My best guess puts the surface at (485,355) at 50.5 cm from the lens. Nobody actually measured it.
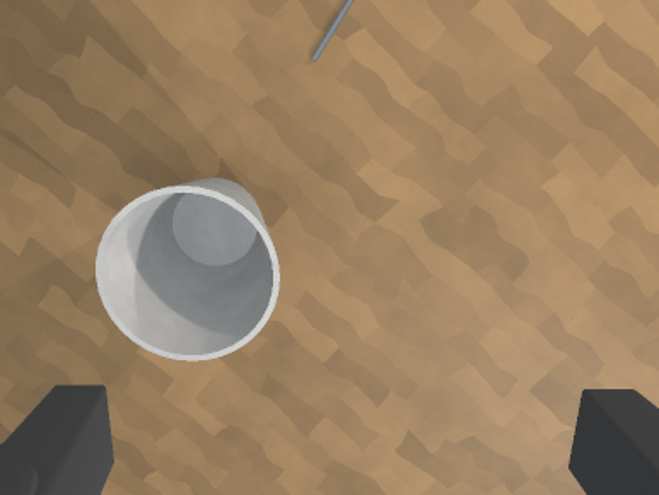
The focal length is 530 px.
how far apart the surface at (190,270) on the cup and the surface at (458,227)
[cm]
17.3 cm.

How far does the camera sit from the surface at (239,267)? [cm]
33.1 cm.

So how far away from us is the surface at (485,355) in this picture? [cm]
38.1 cm.

